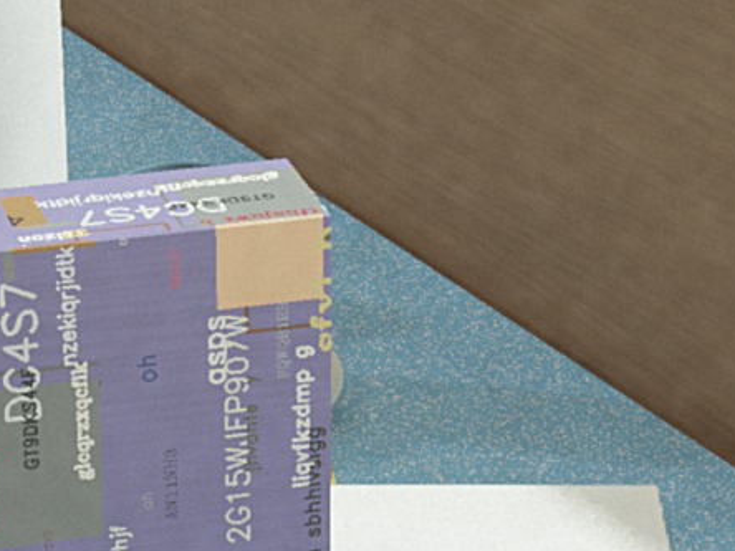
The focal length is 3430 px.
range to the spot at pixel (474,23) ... 182.2 centimetres
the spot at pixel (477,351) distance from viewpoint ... 176.2 centimetres
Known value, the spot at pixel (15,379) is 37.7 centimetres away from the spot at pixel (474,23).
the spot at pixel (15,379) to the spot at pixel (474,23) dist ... 37.7 centimetres
